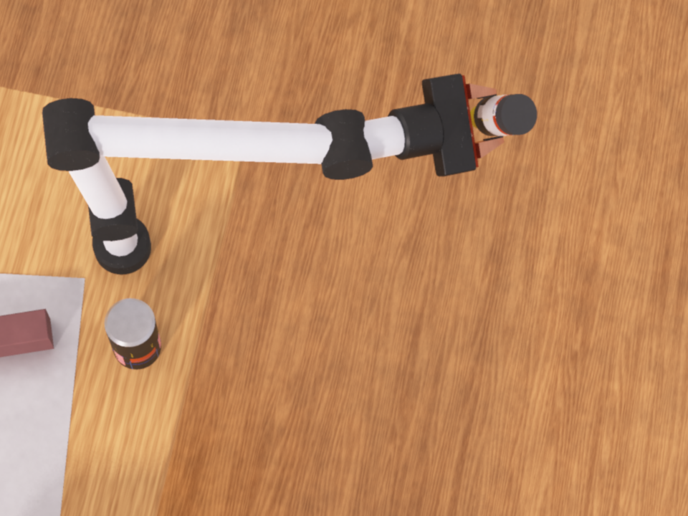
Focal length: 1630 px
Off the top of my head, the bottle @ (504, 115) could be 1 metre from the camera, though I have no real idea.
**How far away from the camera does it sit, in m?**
1.98 metres

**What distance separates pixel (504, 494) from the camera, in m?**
3.09 metres

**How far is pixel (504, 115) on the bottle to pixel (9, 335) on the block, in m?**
0.73 metres

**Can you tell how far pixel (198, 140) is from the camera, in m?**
1.9 metres

